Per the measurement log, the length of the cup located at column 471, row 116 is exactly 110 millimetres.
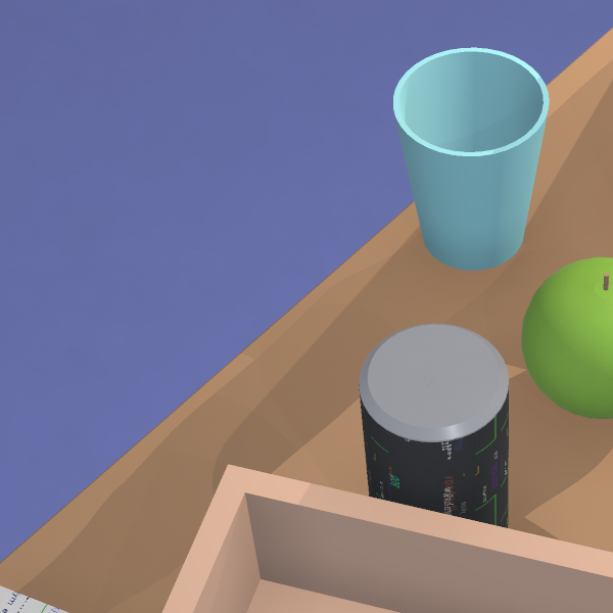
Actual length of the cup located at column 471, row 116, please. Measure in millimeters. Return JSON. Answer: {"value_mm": 110}
